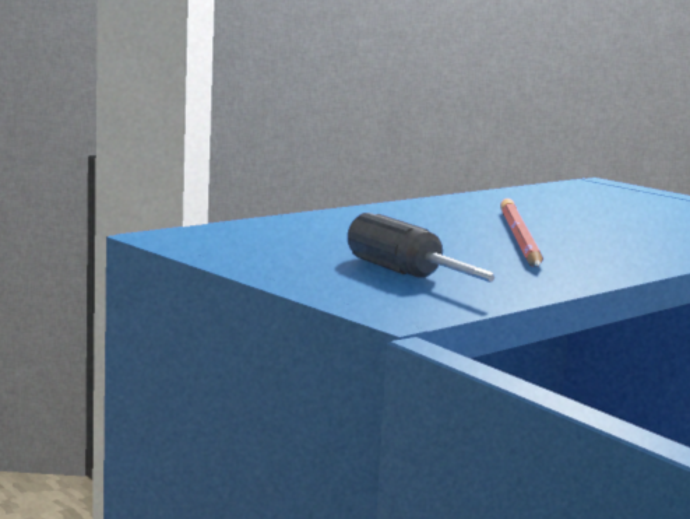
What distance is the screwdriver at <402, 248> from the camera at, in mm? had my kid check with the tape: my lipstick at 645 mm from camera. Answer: Roughly 562 mm.
